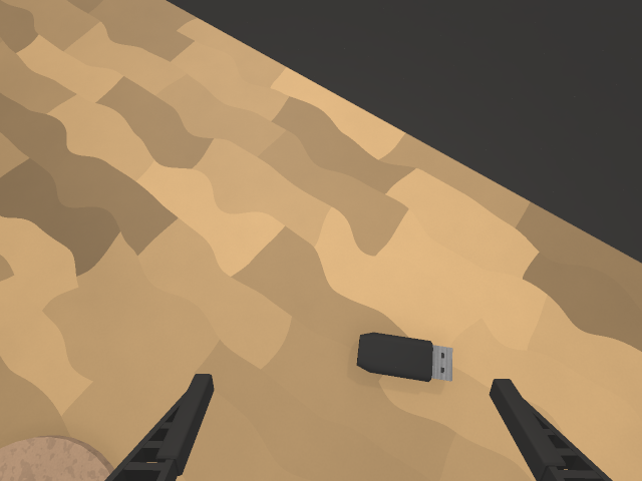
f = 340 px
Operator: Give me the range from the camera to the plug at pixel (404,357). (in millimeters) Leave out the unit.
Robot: 148
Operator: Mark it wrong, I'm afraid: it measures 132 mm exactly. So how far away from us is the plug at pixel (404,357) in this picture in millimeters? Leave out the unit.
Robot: 132
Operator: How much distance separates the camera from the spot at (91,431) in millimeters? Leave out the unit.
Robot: 133
